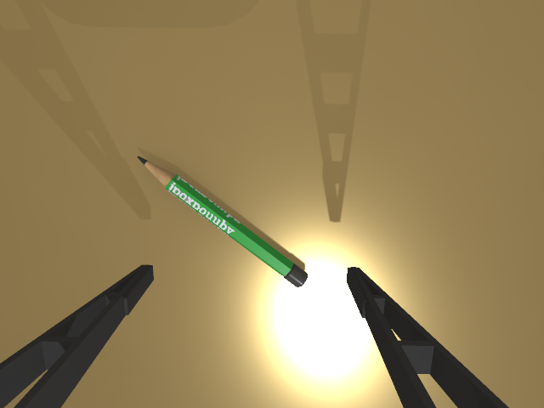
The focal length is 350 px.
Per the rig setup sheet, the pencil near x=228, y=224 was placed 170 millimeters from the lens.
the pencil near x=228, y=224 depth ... 170 millimeters.
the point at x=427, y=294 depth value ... 188 millimeters.
